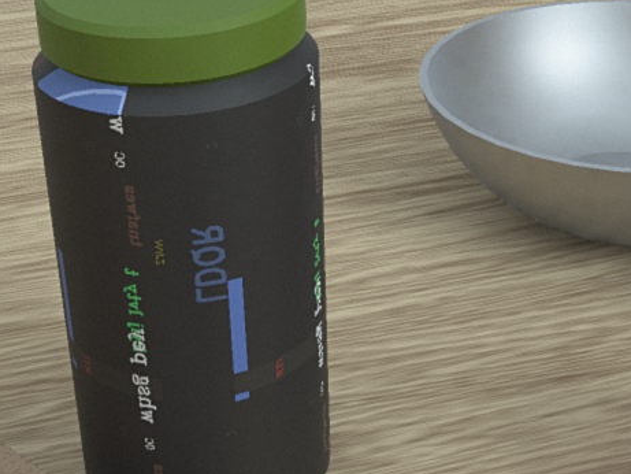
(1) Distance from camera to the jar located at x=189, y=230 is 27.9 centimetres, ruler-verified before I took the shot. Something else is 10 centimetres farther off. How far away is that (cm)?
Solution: 37.9 centimetres
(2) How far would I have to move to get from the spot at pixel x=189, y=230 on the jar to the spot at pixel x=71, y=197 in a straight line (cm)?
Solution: about 2.6 centimetres
